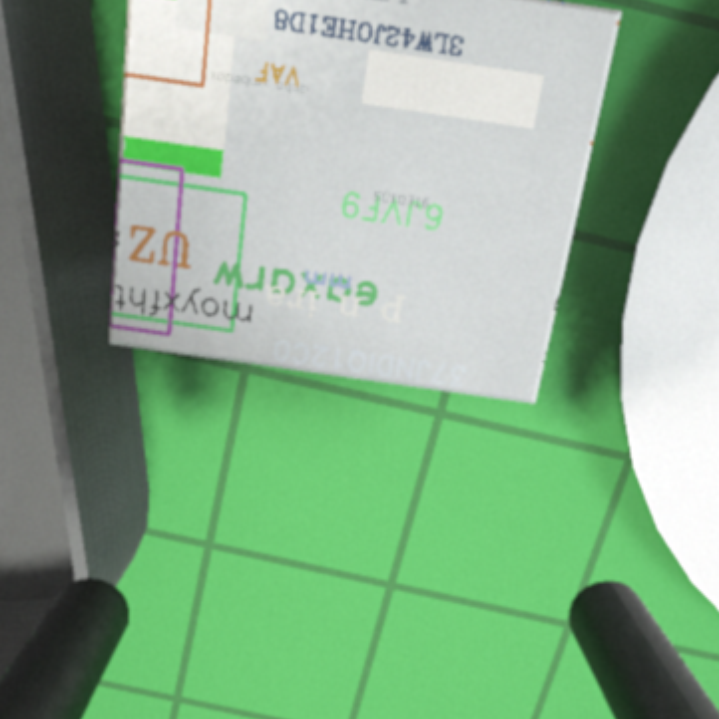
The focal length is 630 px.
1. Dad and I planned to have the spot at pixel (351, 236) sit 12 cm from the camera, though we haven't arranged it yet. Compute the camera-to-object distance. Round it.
10 cm
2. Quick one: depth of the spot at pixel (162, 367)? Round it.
18 cm
